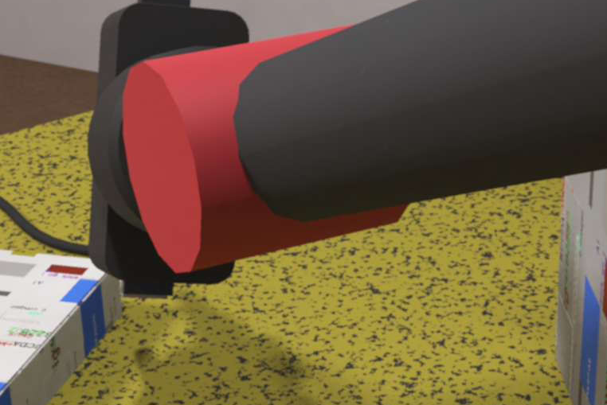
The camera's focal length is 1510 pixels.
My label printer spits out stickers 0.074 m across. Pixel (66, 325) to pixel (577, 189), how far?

0.228 m.

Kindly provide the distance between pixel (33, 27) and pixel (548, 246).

3.312 m.

